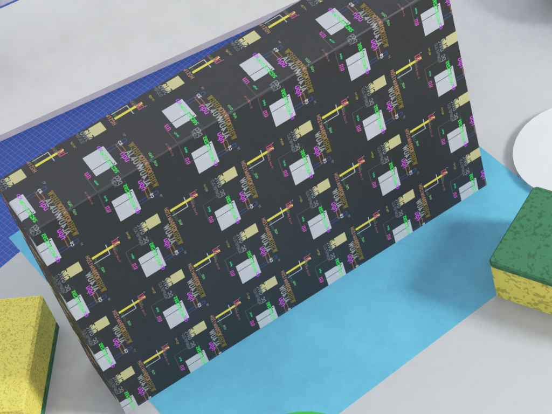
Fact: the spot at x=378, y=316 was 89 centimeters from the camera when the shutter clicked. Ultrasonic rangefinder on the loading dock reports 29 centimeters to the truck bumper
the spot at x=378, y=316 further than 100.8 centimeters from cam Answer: no
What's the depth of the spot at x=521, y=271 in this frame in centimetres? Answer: 84.9 centimeters
